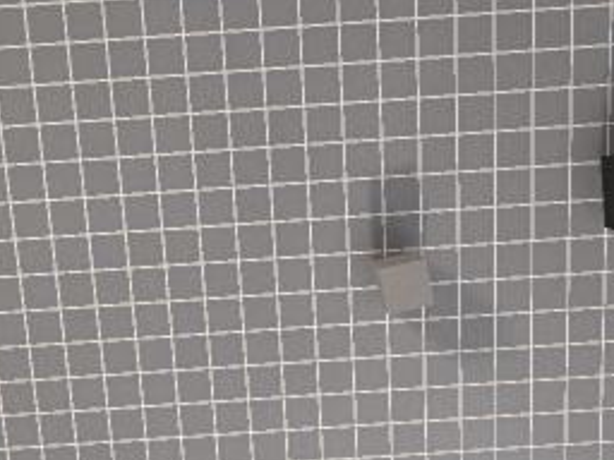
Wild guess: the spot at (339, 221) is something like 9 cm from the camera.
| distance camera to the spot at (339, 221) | 40 cm |
